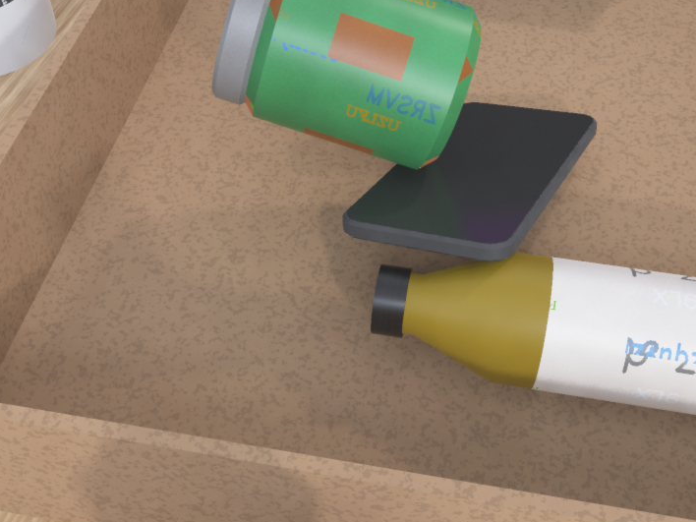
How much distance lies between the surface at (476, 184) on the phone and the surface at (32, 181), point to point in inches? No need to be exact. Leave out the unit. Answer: 8
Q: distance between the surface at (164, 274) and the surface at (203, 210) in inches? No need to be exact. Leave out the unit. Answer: 2
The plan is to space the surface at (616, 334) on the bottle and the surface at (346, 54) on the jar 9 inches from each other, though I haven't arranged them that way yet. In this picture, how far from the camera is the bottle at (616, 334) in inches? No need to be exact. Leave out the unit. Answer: 14
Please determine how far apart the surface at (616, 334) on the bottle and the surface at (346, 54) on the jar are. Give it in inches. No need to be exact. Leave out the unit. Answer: 6
